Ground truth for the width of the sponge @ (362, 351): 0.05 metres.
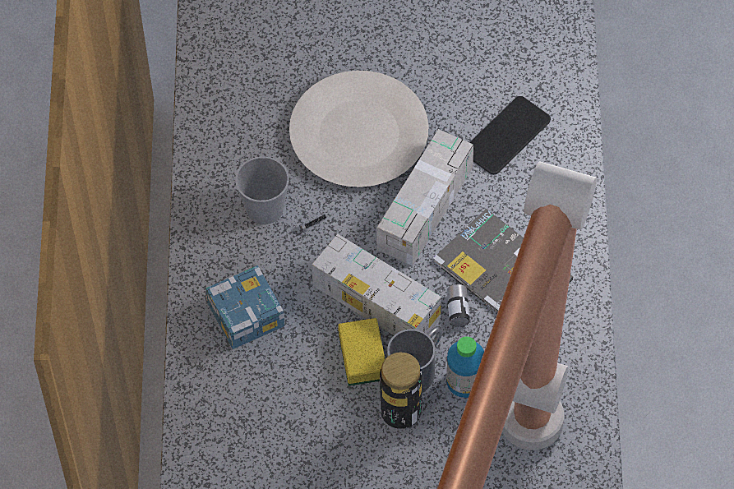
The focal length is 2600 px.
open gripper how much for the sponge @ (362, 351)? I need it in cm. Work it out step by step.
Actual size ≈ 5.0 cm (given)
No estimate is needed, so the answer is 5.0 cm.
